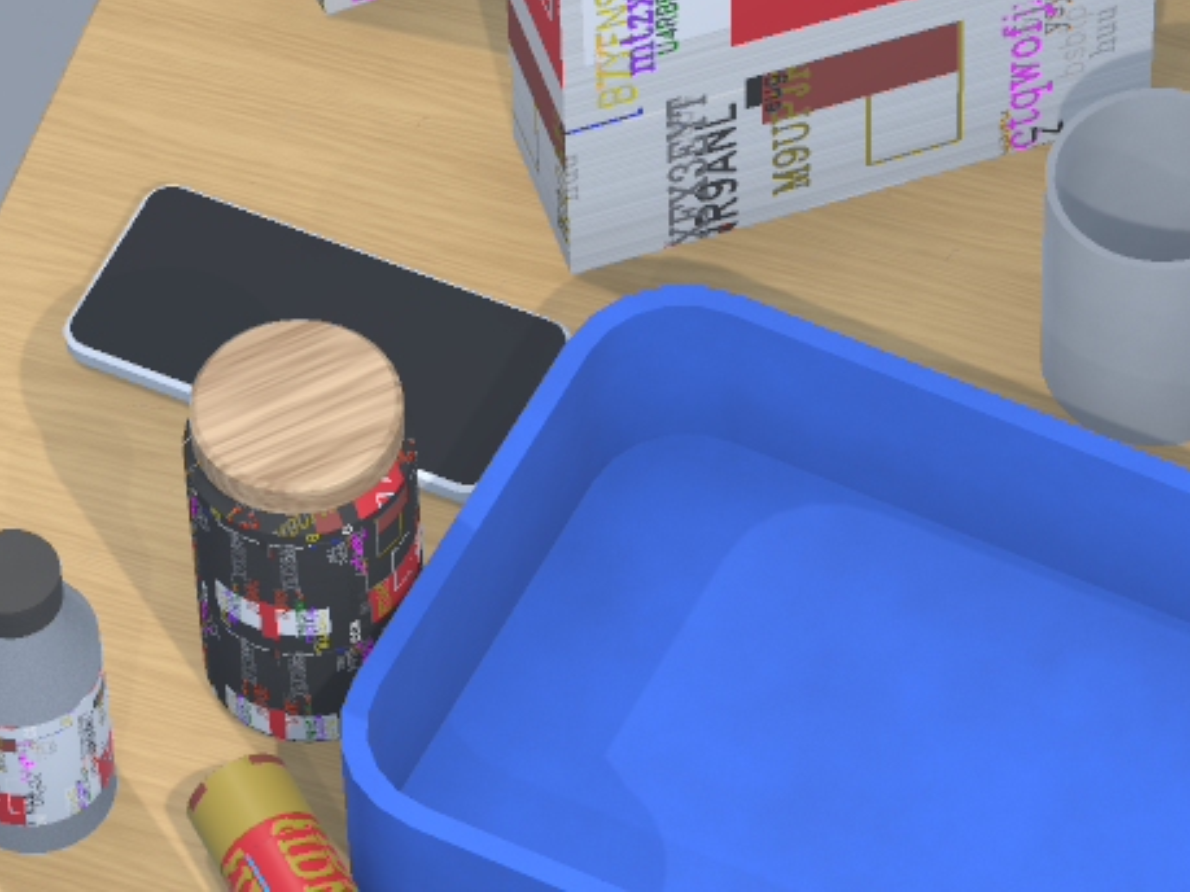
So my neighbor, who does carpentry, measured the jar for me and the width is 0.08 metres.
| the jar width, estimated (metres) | 0.08 |
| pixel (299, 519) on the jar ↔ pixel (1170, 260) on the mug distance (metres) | 0.4 |
